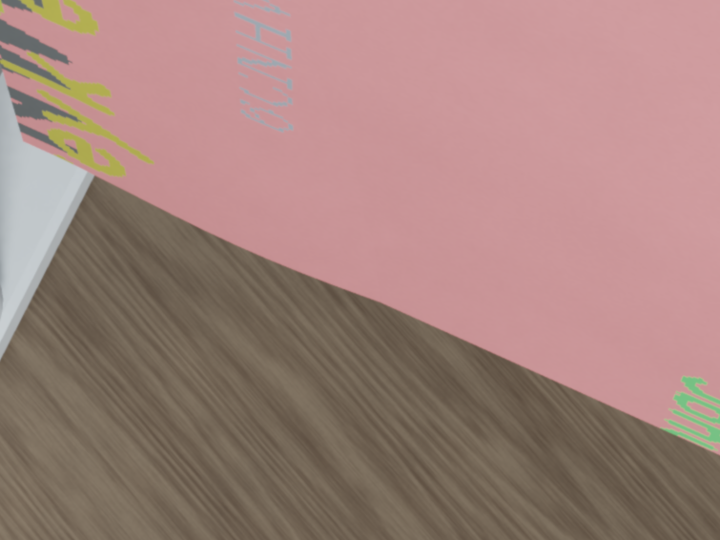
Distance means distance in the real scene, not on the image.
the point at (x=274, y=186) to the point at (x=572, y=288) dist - 44 mm
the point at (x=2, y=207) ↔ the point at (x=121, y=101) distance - 262 mm
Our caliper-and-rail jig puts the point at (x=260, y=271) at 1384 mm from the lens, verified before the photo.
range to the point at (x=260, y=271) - 1384 mm
